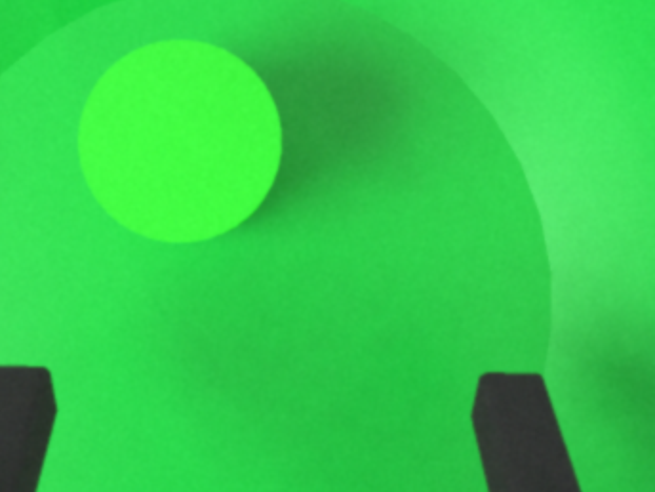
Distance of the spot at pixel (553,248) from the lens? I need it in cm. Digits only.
11.9
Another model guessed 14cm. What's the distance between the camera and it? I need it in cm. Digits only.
11.9
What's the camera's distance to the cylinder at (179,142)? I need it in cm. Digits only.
9.4
